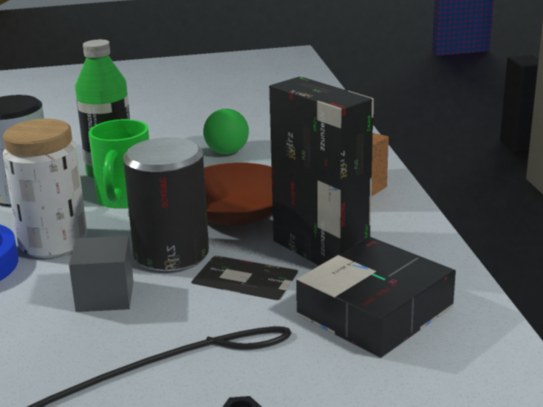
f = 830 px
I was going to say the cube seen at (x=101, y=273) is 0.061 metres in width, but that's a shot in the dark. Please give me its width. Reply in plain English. The cube seen at (x=101, y=273) has a width of 0.055 metres.
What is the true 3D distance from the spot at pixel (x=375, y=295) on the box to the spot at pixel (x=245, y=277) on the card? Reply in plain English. The 3D distance between the spot at pixel (x=375, y=295) on the box and the spot at pixel (x=245, y=277) on the card comes to 0.143 metres.
